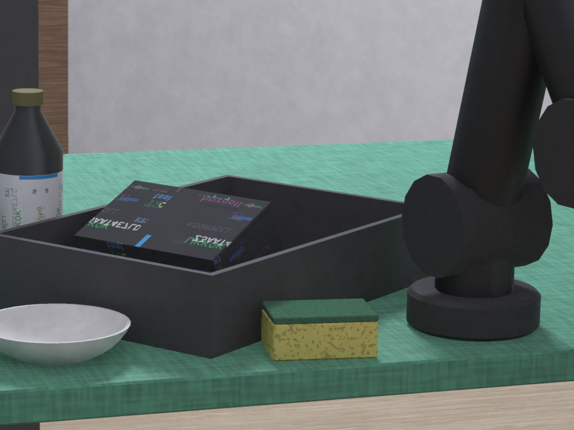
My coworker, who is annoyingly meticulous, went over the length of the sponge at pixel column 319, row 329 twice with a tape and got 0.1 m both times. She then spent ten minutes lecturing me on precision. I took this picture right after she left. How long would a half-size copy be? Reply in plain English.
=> Going by the figure you gave, it's 0.05 m.
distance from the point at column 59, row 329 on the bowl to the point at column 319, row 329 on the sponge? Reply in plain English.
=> I get 0.23 m.
